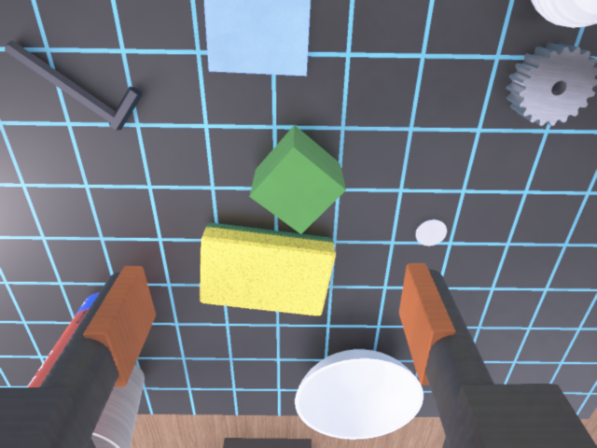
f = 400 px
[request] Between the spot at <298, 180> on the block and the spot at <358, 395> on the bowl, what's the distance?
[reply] about 28 centimeters
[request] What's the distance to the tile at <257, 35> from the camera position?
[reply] about 25 centimeters
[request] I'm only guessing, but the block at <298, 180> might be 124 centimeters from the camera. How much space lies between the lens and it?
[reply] about 26 centimeters
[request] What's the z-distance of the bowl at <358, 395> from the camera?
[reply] about 43 centimeters
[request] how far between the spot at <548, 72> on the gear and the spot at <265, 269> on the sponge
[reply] about 23 centimeters
